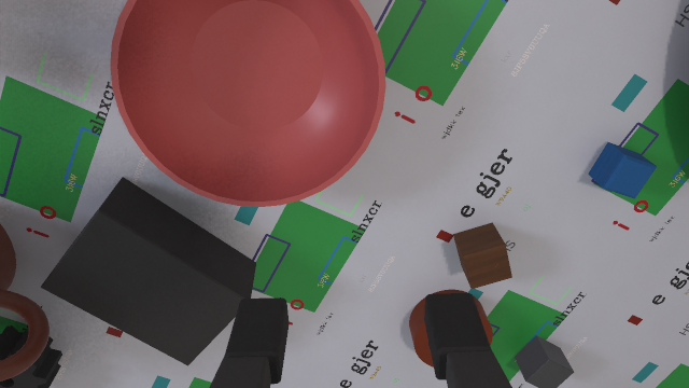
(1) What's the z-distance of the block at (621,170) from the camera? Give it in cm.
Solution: 28.2 centimetres
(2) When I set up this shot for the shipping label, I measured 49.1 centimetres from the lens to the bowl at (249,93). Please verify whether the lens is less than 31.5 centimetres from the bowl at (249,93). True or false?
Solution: false
